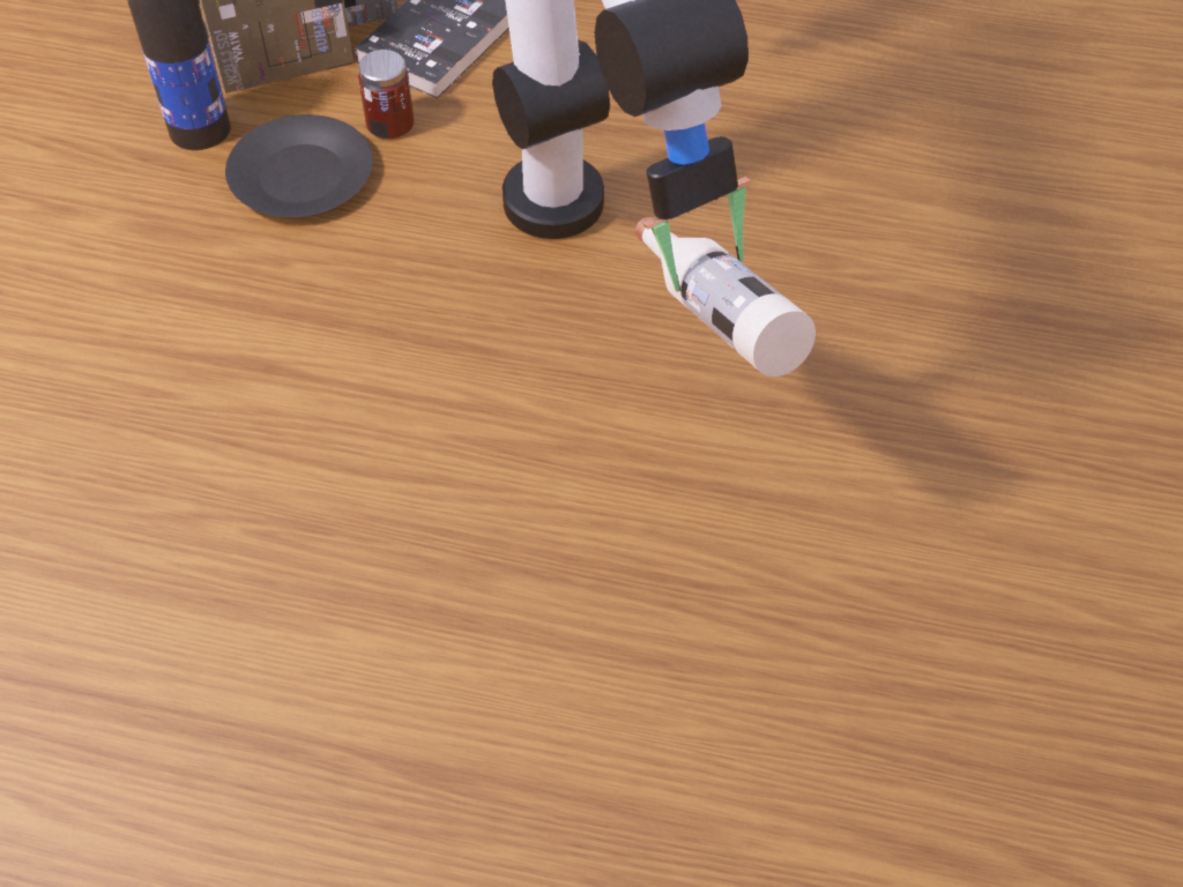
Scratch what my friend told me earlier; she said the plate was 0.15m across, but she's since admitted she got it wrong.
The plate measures 0.2m across.
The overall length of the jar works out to 0.12m.
